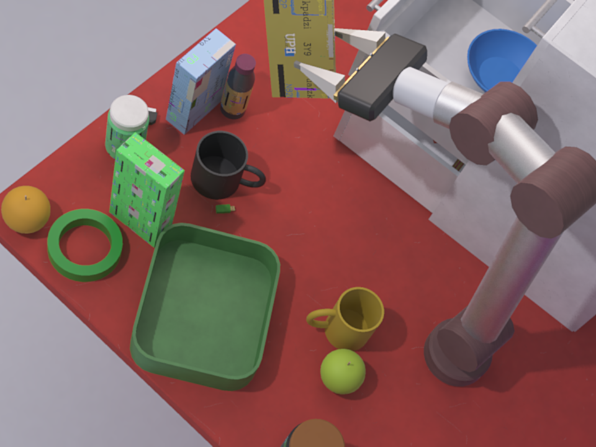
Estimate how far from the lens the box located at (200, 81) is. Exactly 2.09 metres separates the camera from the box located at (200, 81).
2.09 metres
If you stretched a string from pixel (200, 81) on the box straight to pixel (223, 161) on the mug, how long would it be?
0.2 metres
